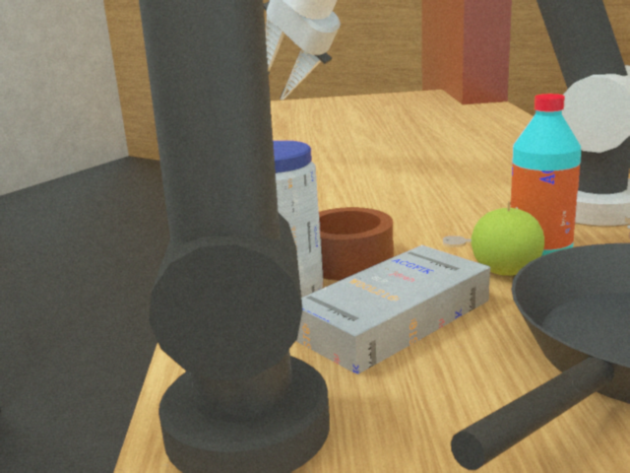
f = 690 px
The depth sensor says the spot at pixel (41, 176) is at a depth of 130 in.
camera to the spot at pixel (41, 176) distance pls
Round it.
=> 130 in.
